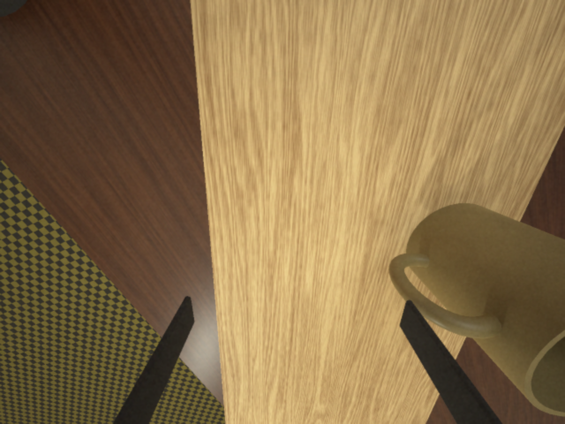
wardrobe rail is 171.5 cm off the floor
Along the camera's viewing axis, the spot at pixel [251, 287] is 21 cm out.
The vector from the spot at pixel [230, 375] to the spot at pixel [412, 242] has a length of 24.2 cm.
